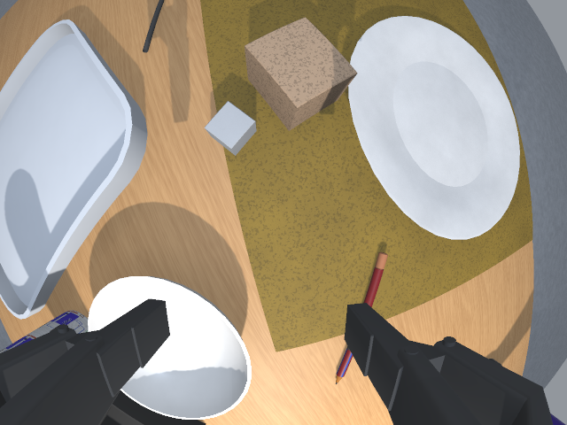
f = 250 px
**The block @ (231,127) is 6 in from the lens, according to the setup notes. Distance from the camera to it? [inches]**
It's 6 in.

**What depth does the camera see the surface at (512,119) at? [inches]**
That's 7 in.

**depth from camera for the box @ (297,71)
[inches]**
That's 5 in.

